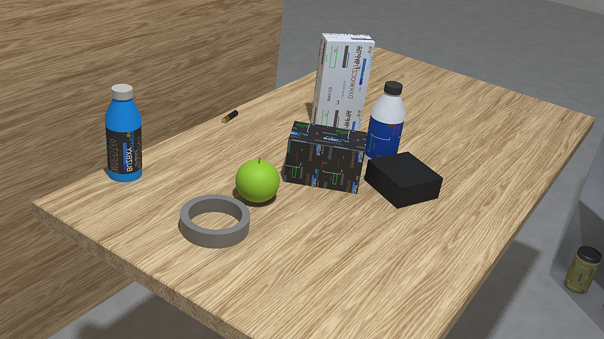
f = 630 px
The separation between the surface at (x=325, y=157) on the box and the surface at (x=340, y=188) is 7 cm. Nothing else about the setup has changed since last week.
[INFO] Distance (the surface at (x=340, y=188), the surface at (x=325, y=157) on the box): 7 cm.
